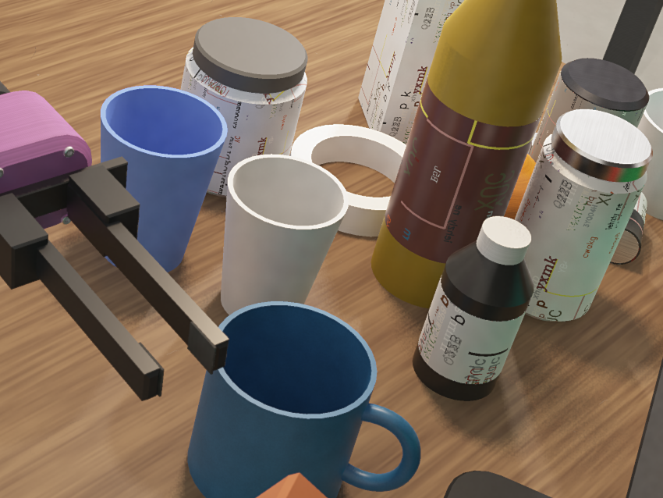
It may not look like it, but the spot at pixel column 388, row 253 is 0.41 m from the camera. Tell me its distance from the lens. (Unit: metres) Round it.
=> According to the information above, 0.41 m.
